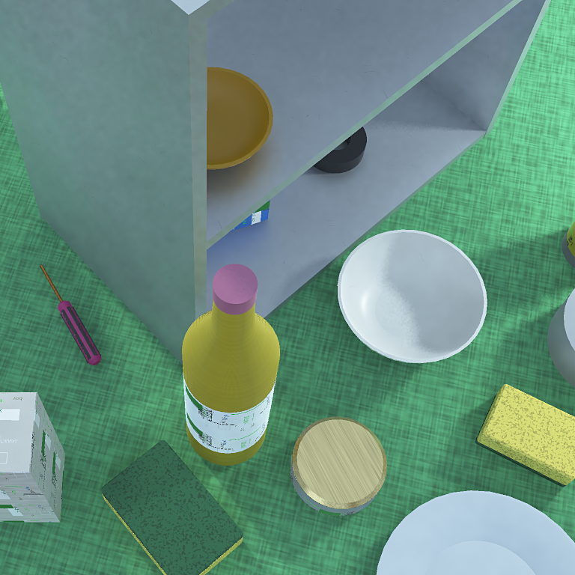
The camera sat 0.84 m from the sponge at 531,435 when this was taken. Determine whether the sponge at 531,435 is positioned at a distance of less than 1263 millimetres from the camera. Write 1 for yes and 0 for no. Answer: 1
